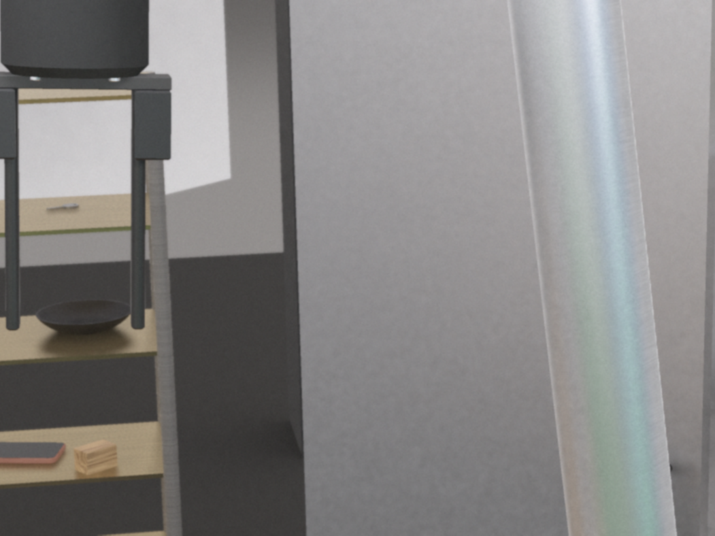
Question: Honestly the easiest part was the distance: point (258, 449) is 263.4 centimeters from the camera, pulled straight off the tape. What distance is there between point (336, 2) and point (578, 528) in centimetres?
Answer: It comes to 67.7 centimeters.

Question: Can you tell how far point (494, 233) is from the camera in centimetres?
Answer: Depth: 110.5 centimeters.

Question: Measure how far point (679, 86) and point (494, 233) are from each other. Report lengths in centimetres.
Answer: Straight line: 15.9 centimeters.

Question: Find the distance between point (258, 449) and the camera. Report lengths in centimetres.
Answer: I'll go with the given 263.4 centimeters.

